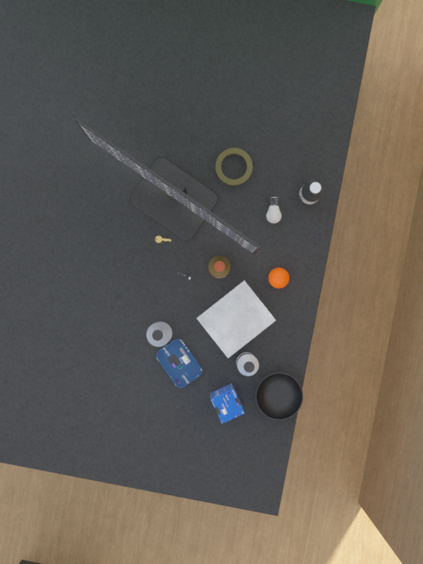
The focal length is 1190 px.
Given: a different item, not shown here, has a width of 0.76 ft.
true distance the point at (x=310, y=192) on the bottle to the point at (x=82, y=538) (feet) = 5
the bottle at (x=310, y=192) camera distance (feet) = 11
